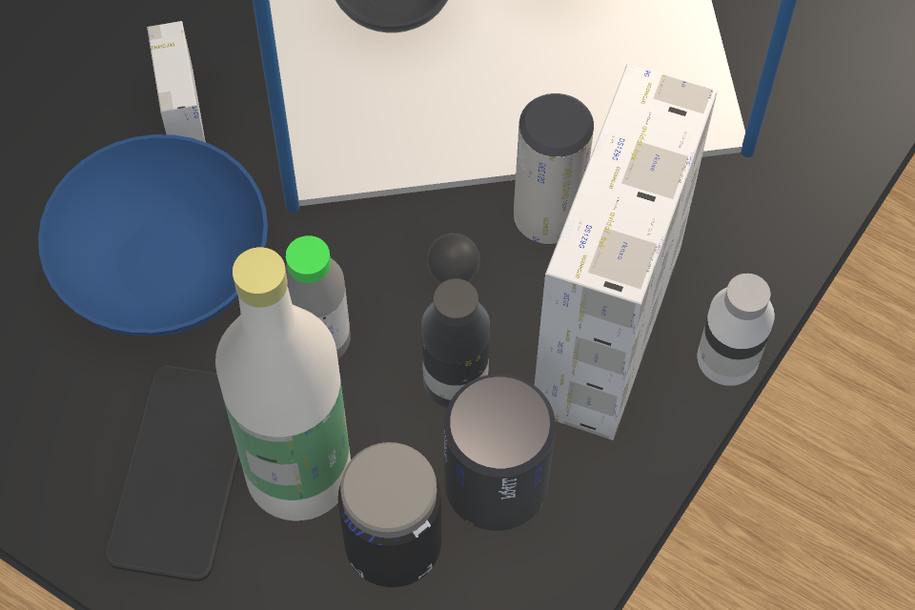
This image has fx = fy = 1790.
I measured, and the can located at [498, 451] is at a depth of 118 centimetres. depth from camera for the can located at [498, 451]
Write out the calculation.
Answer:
Depth: about 118.0 cm (from the question)
Answer: 118.0 cm
